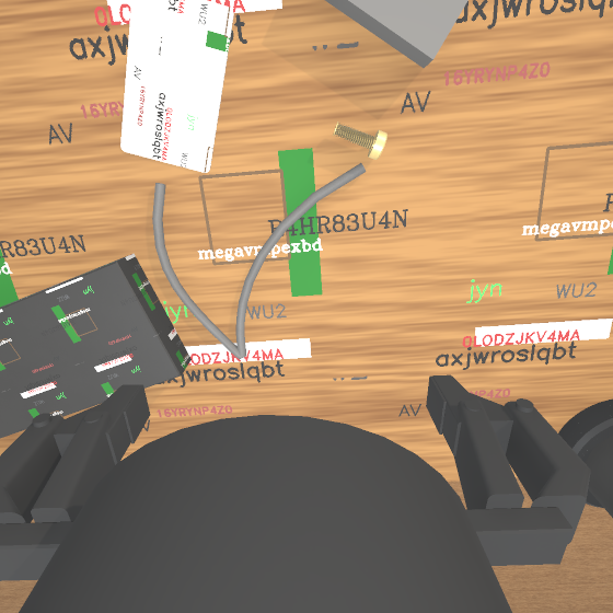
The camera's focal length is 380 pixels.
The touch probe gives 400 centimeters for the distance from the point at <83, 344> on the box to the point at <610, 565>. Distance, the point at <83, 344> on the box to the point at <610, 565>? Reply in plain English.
The answer is 400 centimeters.
